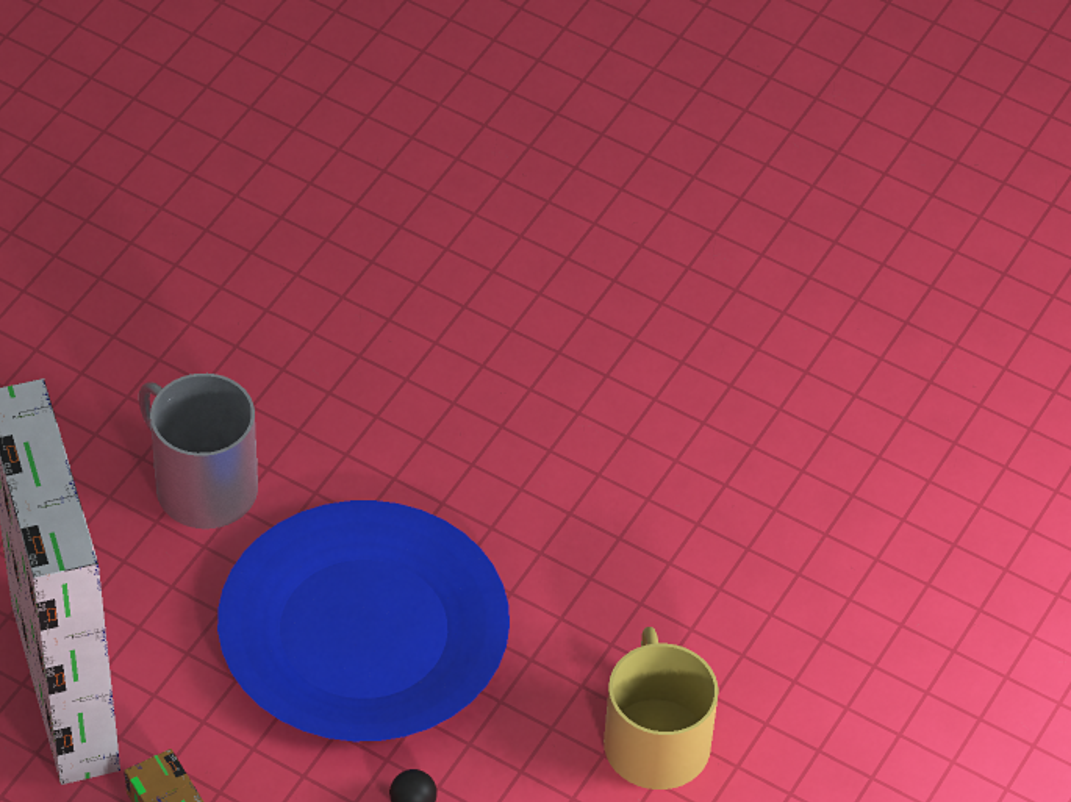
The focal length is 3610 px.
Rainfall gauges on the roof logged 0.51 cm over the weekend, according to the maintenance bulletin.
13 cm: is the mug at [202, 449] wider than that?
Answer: no
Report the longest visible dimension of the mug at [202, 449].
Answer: 14 cm
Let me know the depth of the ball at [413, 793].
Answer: 300 cm
